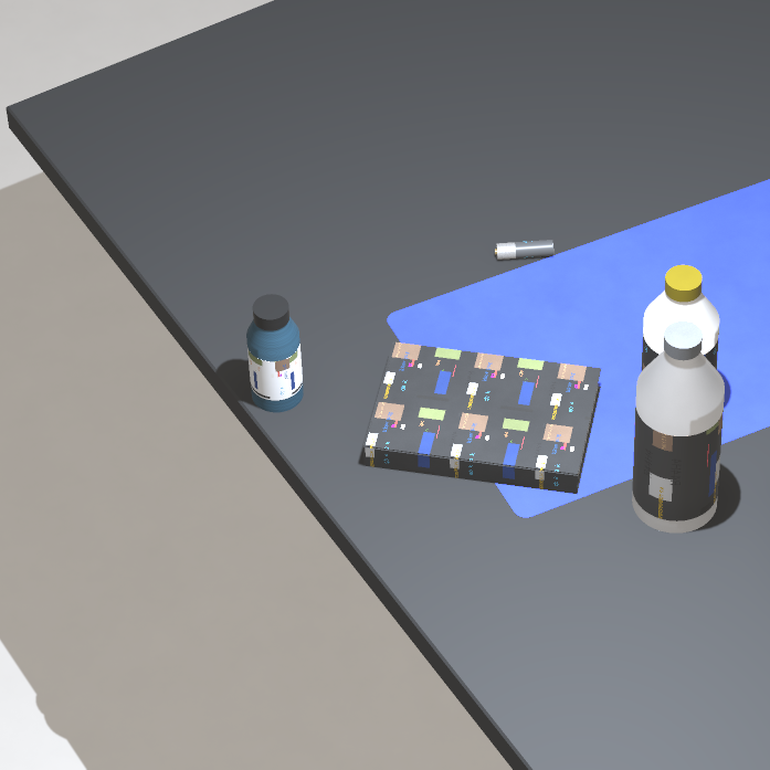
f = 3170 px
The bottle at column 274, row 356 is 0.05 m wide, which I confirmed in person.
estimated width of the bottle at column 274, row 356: 0.05 m.
